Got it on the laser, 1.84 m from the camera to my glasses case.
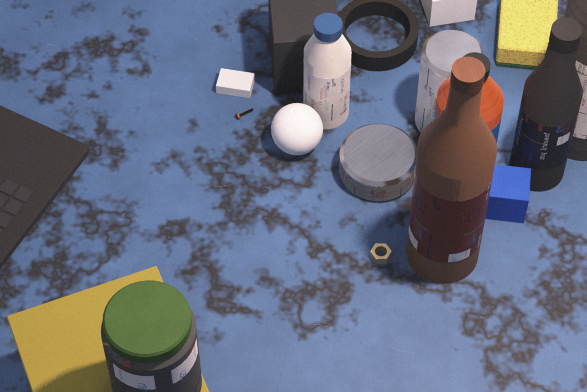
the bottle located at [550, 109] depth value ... 1.54 m
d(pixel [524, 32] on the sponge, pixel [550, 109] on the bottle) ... 0.22 m
